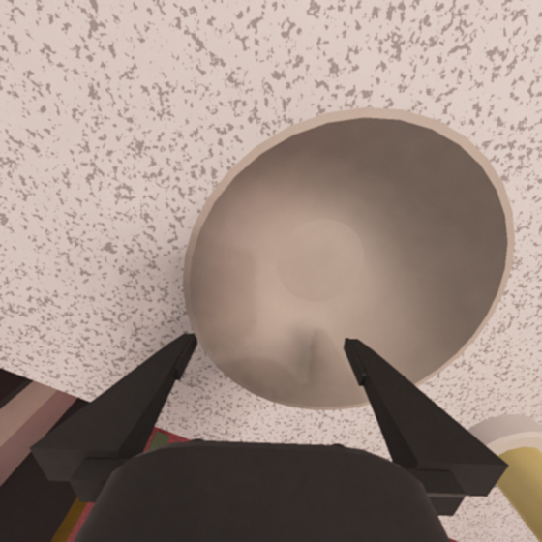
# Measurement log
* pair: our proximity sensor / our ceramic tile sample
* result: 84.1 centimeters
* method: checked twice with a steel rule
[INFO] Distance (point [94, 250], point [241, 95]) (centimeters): 13.6
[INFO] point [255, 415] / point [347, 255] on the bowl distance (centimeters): 18
